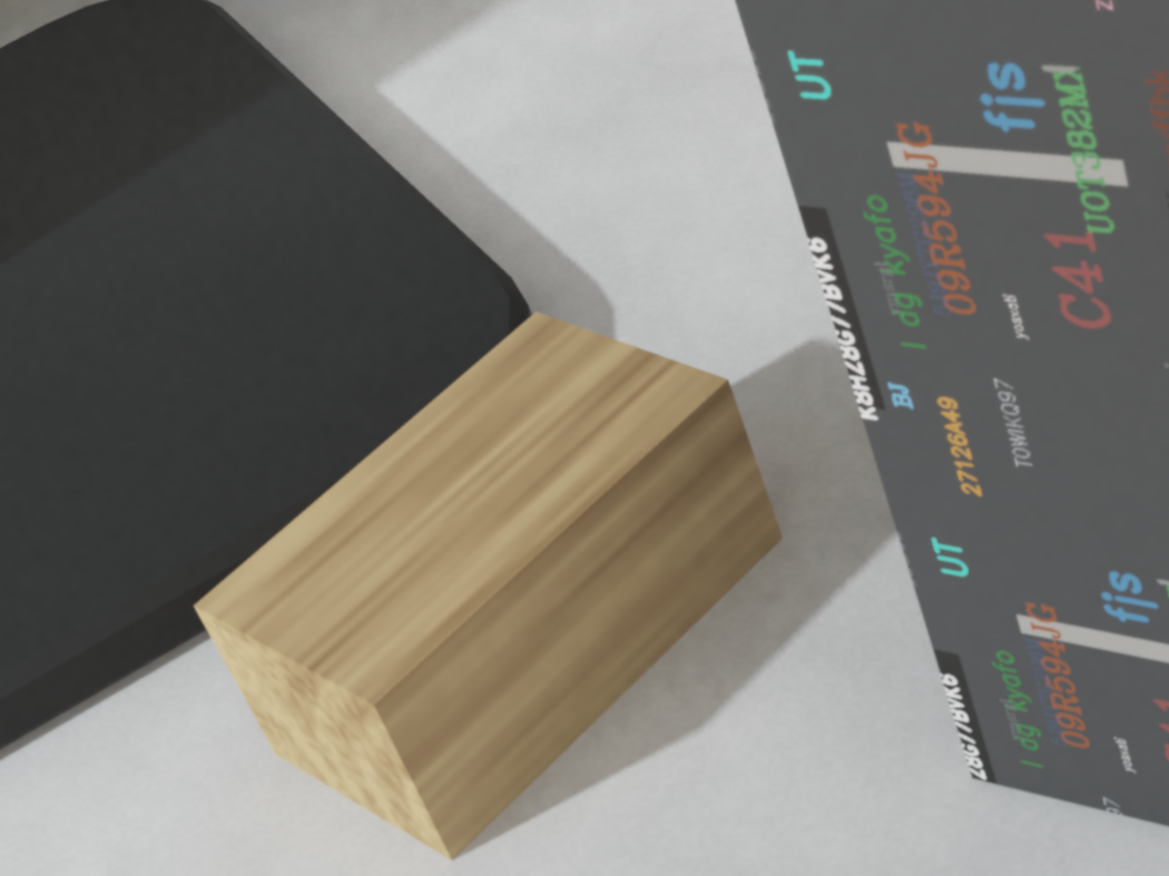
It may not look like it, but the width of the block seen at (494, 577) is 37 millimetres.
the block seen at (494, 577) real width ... 37 millimetres
